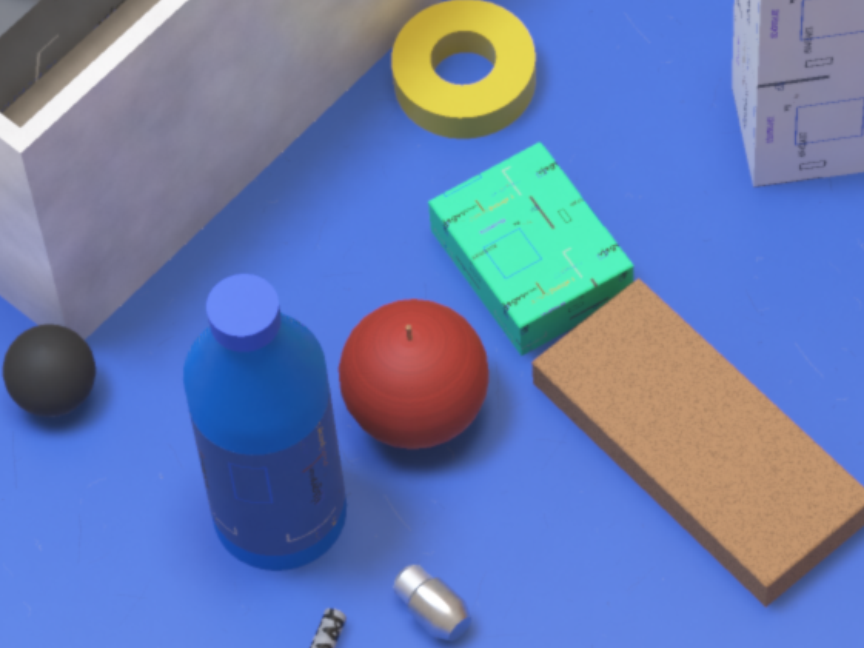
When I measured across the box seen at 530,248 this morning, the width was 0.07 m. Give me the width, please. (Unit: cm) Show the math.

True size = 7.0 cm, as given
So the width is 7.0 cm.
